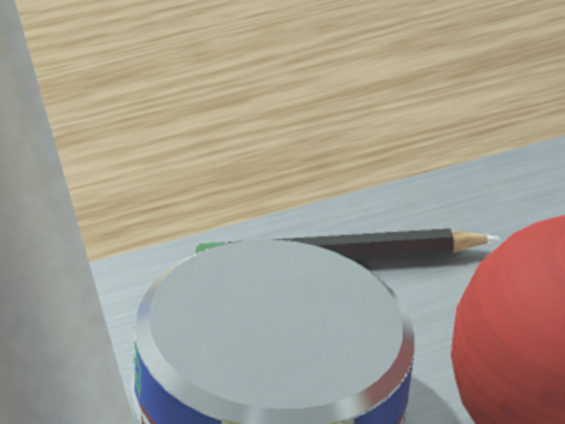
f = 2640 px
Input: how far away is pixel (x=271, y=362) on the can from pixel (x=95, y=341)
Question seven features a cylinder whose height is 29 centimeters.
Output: 40.9 centimeters
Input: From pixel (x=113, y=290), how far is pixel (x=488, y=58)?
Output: 142 centimeters
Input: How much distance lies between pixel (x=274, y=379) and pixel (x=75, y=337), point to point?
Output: 41.4 centimeters
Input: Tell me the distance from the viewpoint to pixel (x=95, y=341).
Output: 37.9 centimeters
